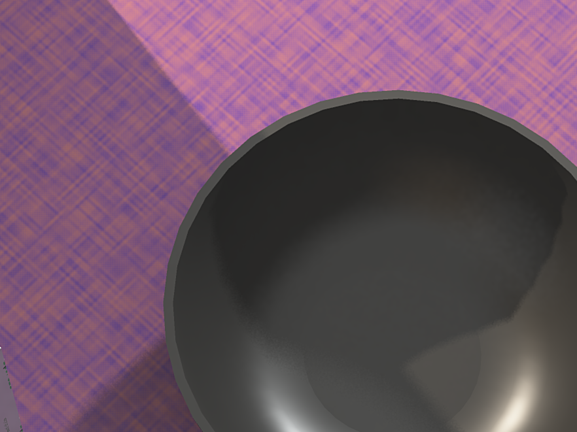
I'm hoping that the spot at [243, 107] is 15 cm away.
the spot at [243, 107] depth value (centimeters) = 83.3
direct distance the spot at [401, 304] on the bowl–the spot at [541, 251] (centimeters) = 4.9
